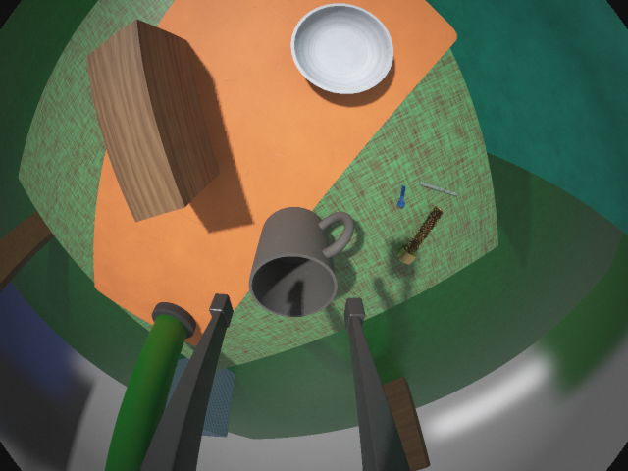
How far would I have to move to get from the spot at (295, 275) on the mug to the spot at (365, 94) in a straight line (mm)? 226
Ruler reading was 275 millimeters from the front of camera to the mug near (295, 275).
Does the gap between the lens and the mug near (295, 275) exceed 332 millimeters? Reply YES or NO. NO.
